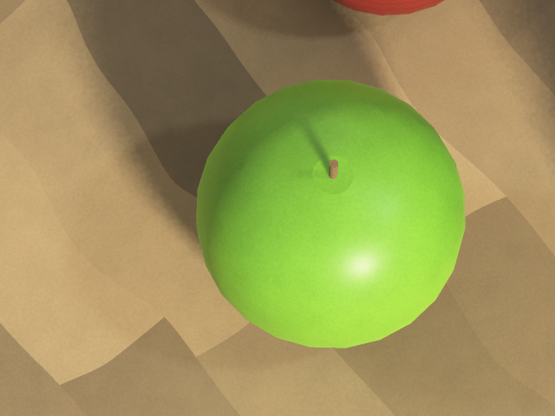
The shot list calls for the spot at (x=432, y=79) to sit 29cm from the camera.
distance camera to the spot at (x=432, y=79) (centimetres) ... 67.1
